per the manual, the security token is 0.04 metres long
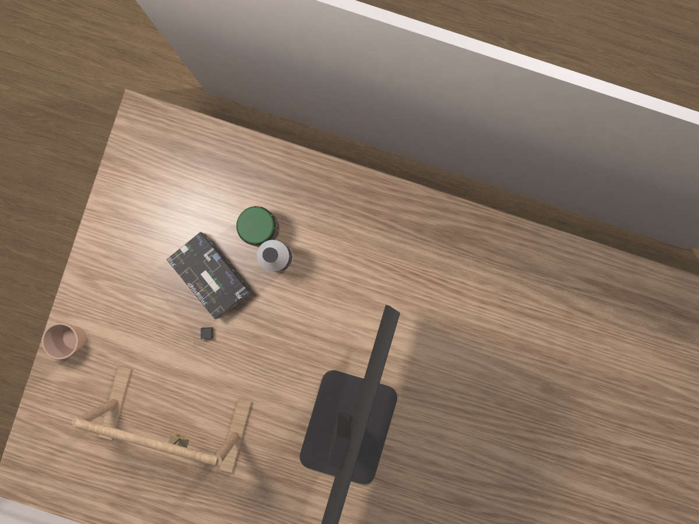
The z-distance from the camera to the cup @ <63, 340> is 1.73 metres.
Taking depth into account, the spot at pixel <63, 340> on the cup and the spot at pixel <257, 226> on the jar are 0.51 metres apart.
